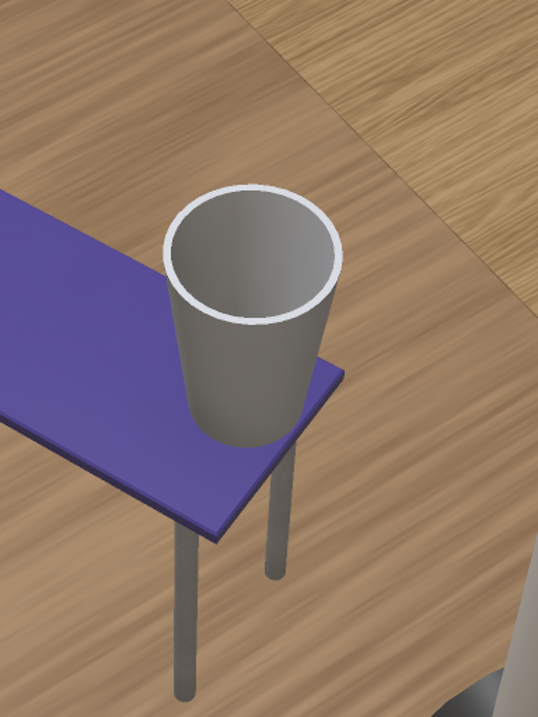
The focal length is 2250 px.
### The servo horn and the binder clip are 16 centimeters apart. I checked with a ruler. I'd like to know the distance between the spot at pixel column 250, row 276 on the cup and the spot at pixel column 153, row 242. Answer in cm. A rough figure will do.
30 centimeters

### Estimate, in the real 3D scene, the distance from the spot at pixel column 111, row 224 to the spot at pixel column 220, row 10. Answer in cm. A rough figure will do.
17 centimeters

